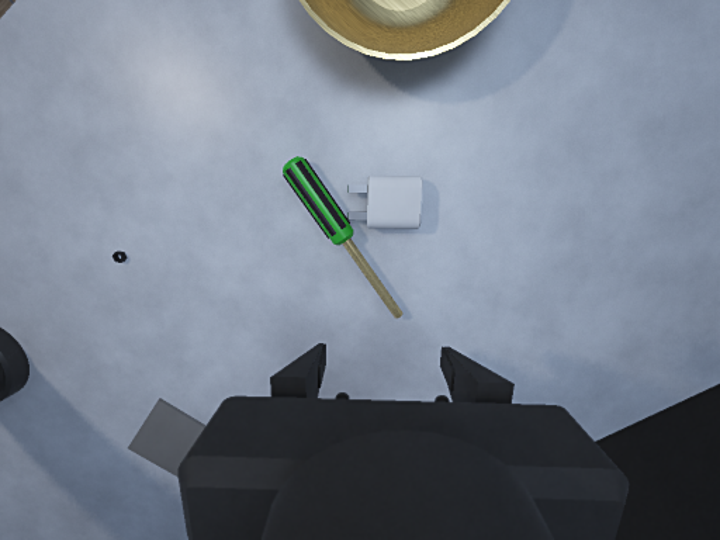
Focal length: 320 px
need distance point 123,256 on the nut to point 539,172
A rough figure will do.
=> 37 centimeters
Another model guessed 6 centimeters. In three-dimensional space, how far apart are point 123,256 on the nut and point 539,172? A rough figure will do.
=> 37 centimeters
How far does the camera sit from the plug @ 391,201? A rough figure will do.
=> 25 centimeters
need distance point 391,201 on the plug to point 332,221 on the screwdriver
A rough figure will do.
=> 5 centimeters
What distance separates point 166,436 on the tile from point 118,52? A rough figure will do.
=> 37 centimeters
